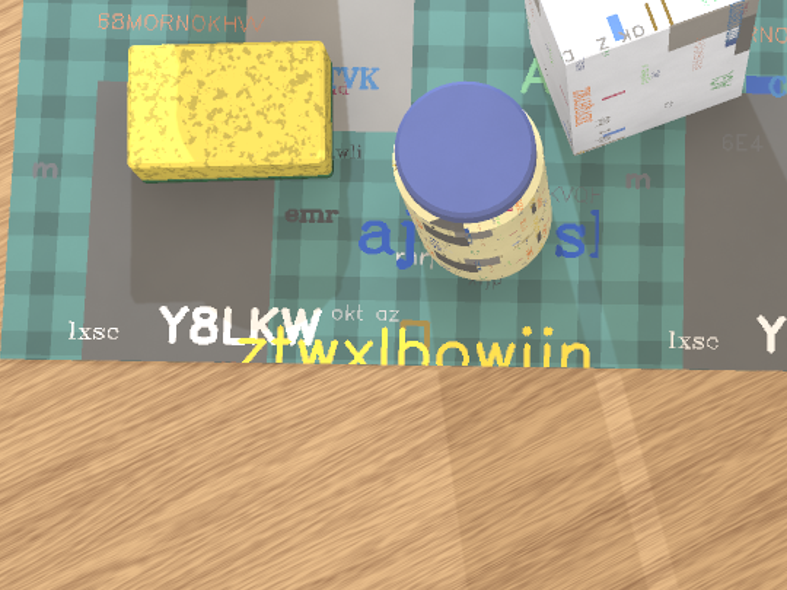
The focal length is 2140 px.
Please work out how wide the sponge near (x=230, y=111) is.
0.069 meters
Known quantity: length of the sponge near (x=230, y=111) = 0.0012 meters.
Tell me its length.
That 0.0012 meters doesn't fit this picture. I'd estimate 0.101 meters.
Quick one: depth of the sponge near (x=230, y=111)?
1.076 meters
